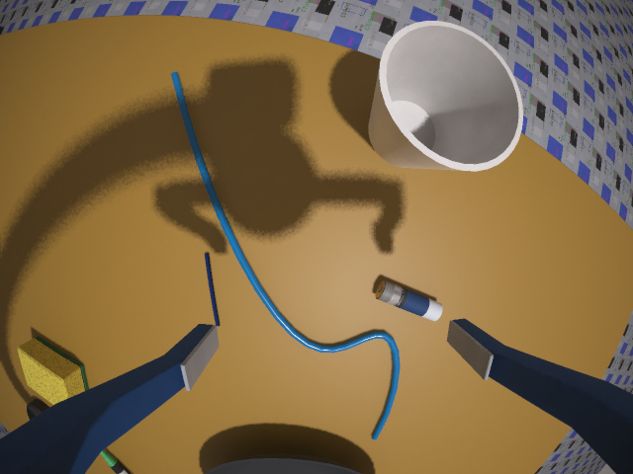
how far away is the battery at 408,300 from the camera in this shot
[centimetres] 18.3 cm
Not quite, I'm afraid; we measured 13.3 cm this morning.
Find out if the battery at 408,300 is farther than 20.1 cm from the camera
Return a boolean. False
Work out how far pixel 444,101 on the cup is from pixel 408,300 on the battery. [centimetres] 9.8 cm
